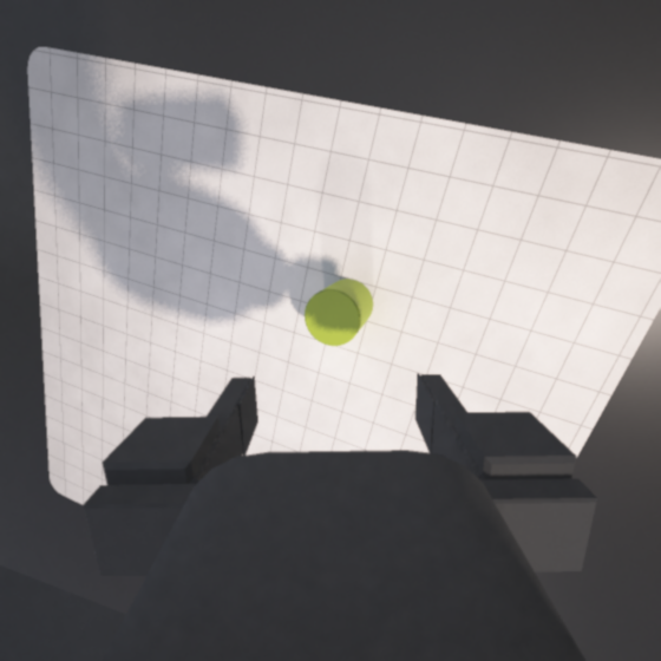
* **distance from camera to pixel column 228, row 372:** 11 inches
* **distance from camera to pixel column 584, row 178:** 7.2 inches
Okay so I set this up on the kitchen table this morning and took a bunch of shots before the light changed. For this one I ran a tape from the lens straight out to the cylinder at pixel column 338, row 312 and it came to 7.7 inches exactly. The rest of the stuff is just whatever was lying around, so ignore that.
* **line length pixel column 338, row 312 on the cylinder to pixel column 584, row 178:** 5.5 inches
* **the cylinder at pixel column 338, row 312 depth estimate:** 7.7 inches
